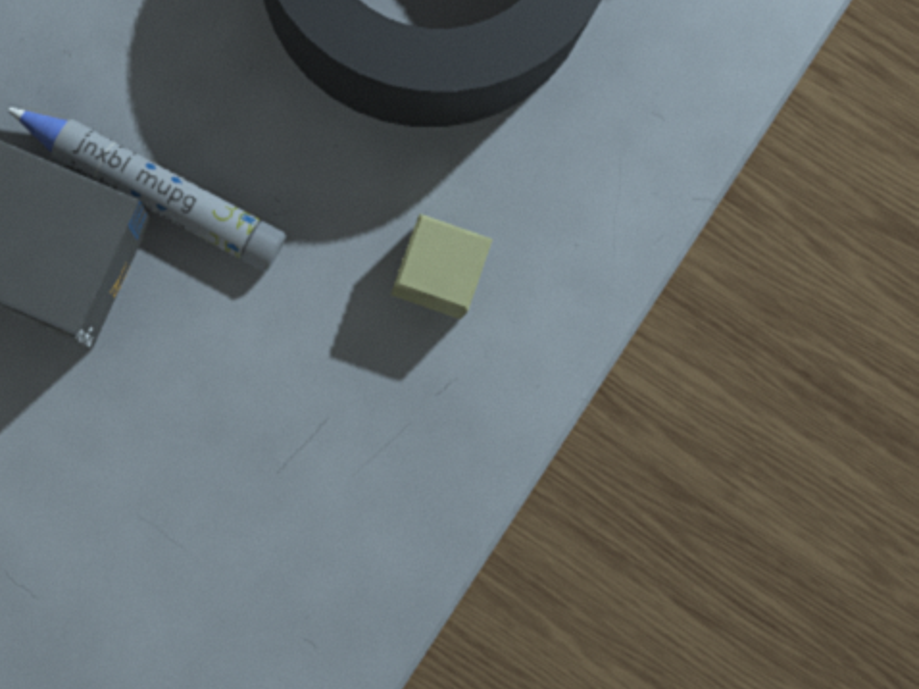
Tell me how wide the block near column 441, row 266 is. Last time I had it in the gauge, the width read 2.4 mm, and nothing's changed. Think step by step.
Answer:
2.4 mm can't be right, so I'll go by the picture.
Depth ≈ 49.8 cm
Endpoints: (404, 254), (477, 279)
Size in pixels = sqrt((477 - 404)^2 + (279 - 254)^2) = 77 px
Focal length ≈ 1570 px
True size = depth * size in pixels / focal length = 49.8 * 77 / 1570 = 2.4 cm
